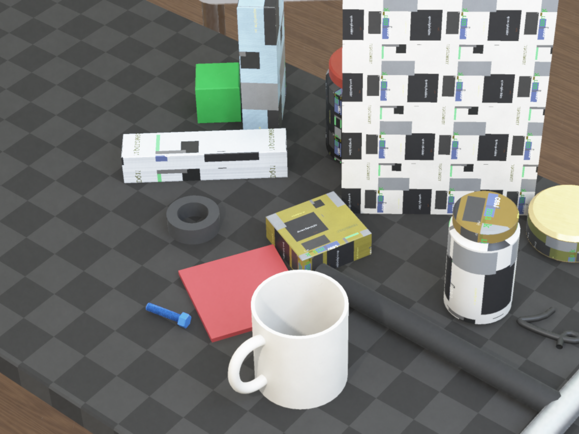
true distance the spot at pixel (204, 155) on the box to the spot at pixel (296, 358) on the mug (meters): 0.33
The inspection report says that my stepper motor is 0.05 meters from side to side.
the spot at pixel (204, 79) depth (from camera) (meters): 1.57
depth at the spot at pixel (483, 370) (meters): 1.28
